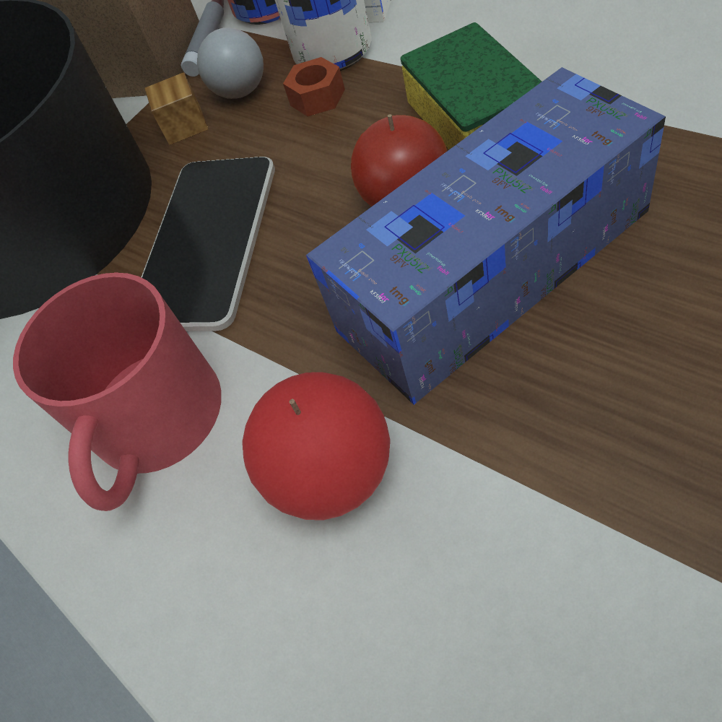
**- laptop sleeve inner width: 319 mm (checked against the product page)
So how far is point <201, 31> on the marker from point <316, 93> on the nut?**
around 157 mm

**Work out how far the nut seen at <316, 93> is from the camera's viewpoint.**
around 527 mm

